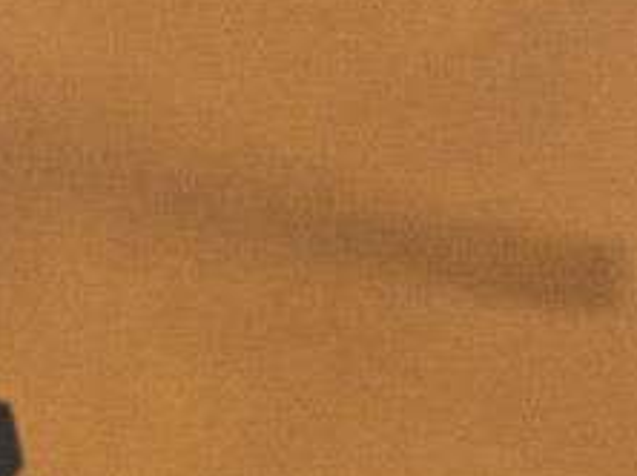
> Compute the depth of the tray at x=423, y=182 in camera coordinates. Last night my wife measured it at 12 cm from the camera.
12 cm.
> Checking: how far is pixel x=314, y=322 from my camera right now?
13 cm.
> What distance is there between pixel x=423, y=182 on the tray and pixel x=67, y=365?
5.6 cm.
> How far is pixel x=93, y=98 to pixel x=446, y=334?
5.3 cm.
